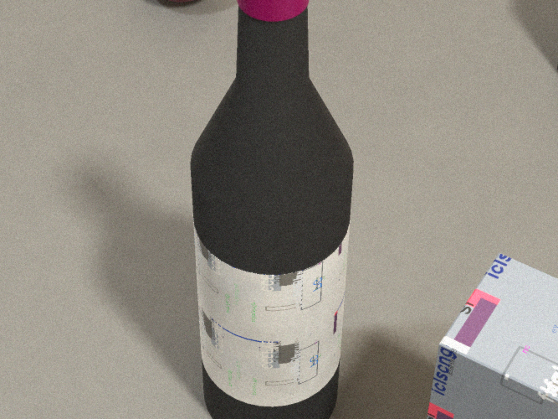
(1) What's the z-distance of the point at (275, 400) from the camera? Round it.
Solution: Around 71 centimetres.
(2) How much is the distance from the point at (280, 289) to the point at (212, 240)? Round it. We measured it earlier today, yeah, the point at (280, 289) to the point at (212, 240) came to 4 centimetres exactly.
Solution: It comes to 4 centimetres.
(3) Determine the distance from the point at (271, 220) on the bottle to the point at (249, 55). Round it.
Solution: Straight line: 8 centimetres.
